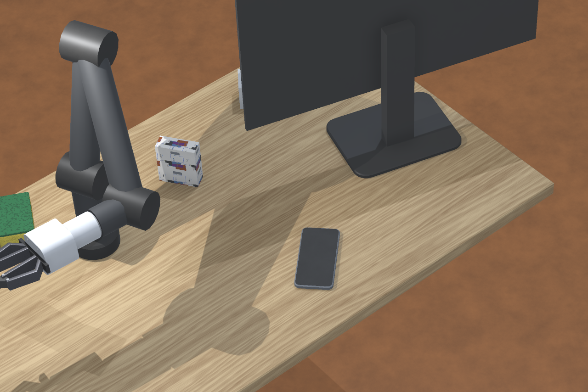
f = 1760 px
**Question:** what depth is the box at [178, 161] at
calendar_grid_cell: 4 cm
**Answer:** 321 cm

